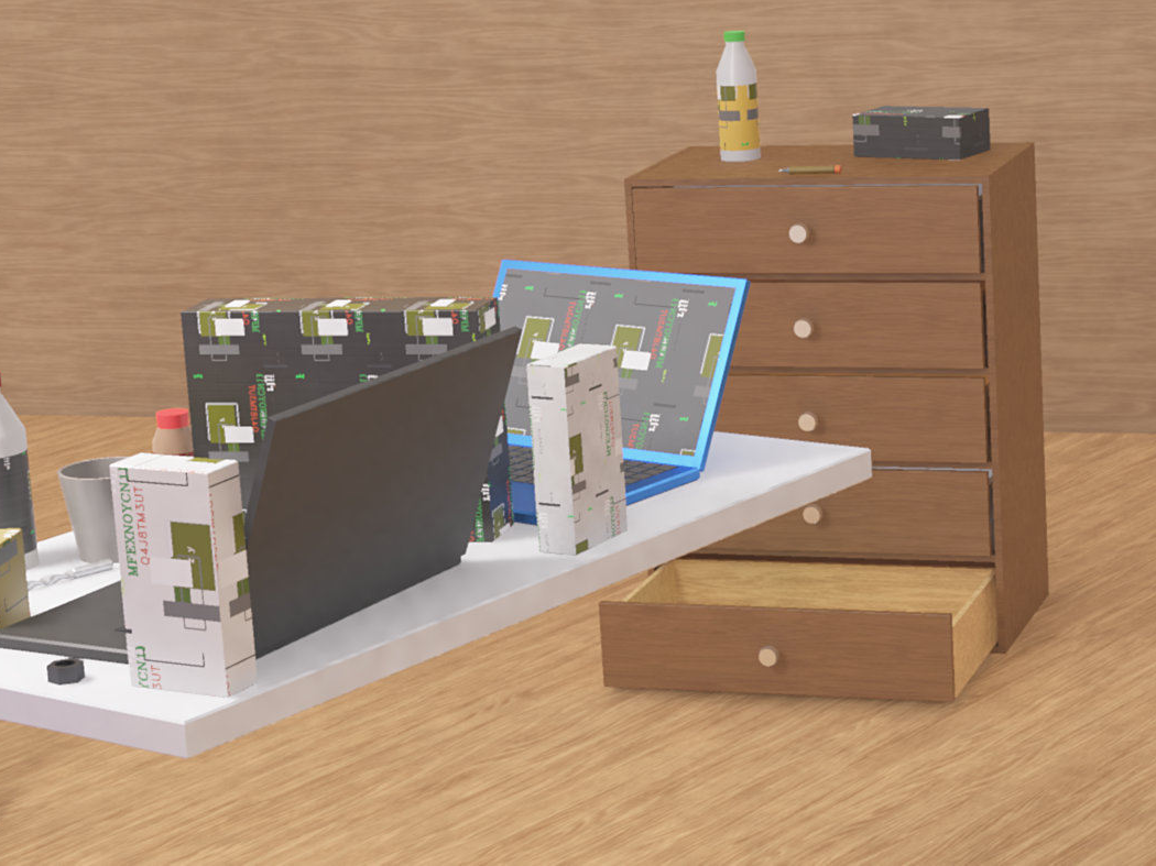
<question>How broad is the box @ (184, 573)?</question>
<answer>0.1 m</answer>
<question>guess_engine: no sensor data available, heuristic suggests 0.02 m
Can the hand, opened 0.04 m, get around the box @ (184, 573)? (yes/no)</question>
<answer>no</answer>
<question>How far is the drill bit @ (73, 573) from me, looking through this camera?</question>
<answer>2.87 m</answer>
